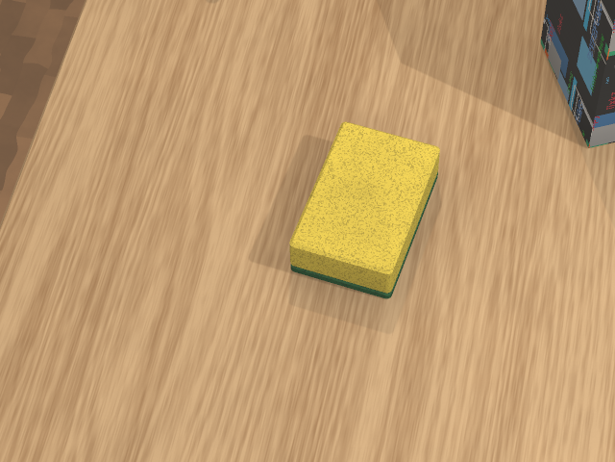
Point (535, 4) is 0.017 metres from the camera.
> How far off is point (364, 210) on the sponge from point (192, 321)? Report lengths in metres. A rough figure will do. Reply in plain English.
They're about 0.13 metres apart.
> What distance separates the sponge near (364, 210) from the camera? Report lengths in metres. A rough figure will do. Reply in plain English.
It's 1.01 metres away.
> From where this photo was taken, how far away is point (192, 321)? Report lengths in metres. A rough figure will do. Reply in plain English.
Around 1.01 metres.
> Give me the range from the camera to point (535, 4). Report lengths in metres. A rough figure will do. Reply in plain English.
0.017 metres can't be right. It looks like about 1.15 metres.
